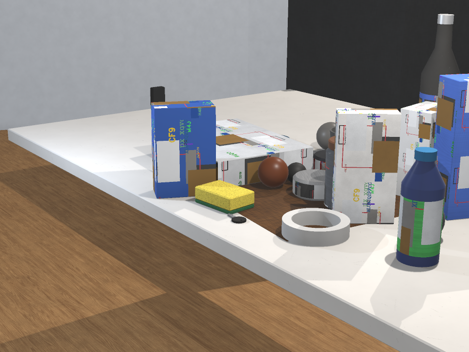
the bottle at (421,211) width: 6 cm
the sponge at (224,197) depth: 126 cm
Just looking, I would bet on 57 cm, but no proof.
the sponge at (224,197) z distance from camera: 126 cm
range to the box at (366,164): 119 cm
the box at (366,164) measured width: 10 cm
